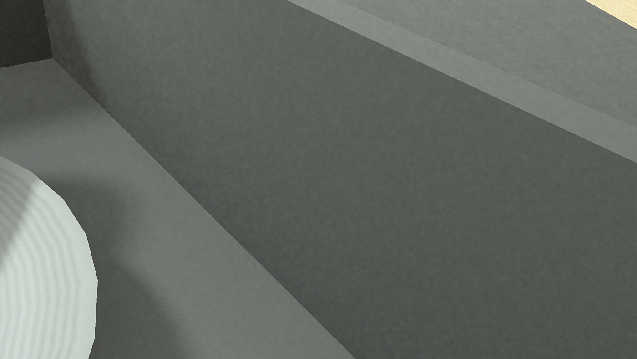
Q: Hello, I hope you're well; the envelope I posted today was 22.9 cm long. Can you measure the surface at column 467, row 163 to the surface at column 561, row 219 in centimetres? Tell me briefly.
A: About 1.8 cm.
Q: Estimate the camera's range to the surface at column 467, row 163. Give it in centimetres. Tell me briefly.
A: Estimated at 11.3 cm.
